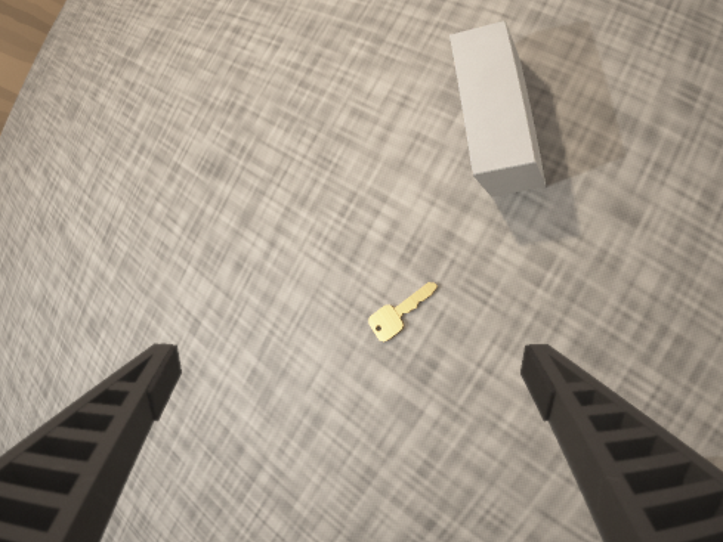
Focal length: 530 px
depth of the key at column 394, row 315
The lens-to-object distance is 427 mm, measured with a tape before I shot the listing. Based on your figure, 427 mm.
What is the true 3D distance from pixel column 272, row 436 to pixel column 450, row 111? I get 332 mm.
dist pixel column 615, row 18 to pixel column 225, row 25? 429 mm
